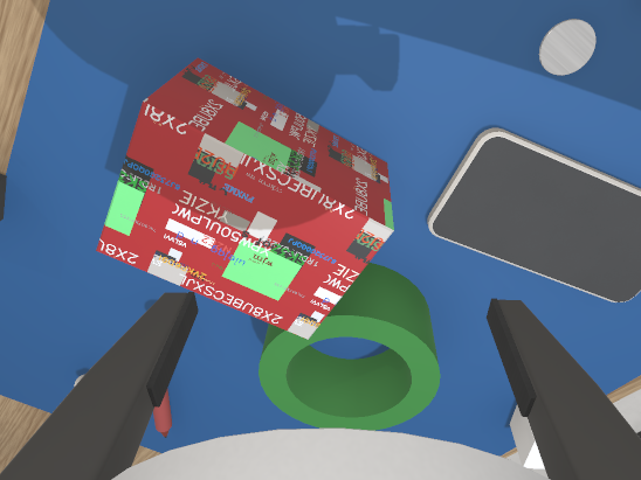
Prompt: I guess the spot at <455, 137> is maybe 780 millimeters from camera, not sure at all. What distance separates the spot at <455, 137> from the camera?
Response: 228 millimeters

